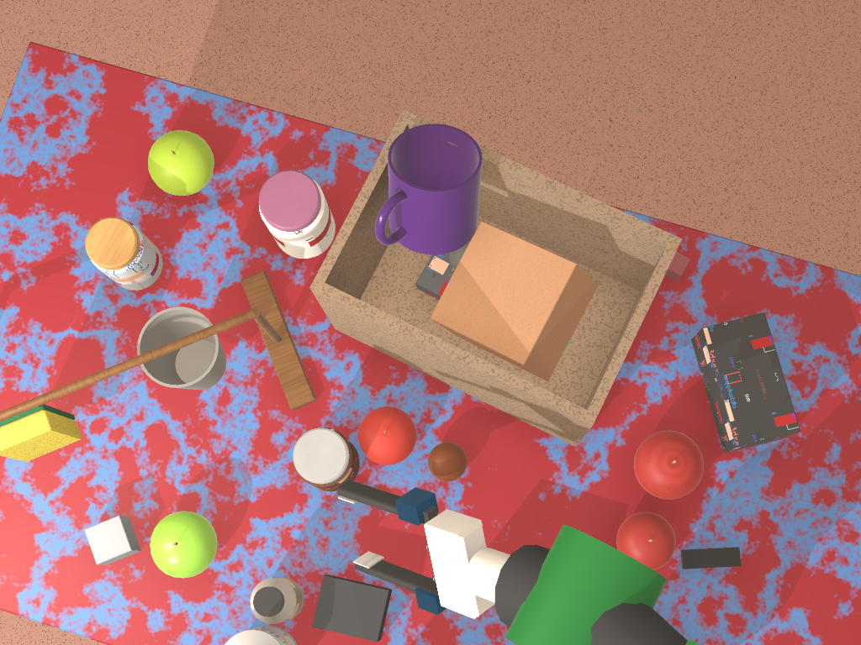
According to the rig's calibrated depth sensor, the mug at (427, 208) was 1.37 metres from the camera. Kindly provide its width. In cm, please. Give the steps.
Distance from the camera = 137.0 cm (from the question)
Endpoints: (388, 181), (478, 197)
Size in the image = √((478 - 388)² + (197 - 181)²) = 91 px
Focal length ≈ 1300 px
Real size = distance from the camera · size in the image / focal length = 137.0 · 91 / 1300 = 9.6 cm
